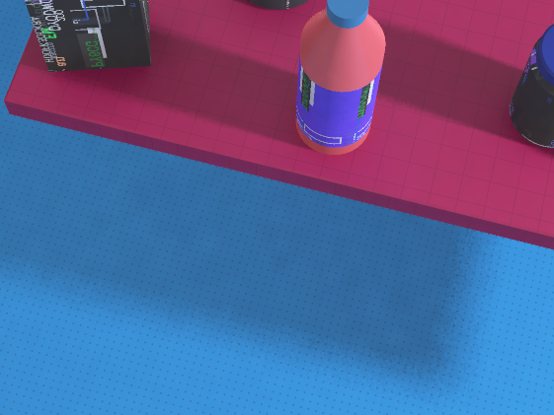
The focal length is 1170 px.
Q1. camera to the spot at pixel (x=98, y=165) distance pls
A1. Along the camera's viewing axis, the spot at pixel (x=98, y=165) is 171 centimetres out.

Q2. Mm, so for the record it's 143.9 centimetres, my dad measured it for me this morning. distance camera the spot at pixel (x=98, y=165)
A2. Measured from the camera, the spot at pixel (x=98, y=165) is 143.9 centimetres away.

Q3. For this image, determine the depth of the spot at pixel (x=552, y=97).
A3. The camera depth at the spot at pixel (x=552, y=97) is 77.6 centimetres.

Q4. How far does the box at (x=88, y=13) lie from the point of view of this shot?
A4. The range from the camera to the box at (x=88, y=13) is 79.3 centimetres.

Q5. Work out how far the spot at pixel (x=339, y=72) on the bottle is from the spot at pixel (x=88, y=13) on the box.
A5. Taking depth into account, the spot at pixel (x=339, y=72) on the bottle and the spot at pixel (x=88, y=13) on the box are 18.4 centimetres apart.

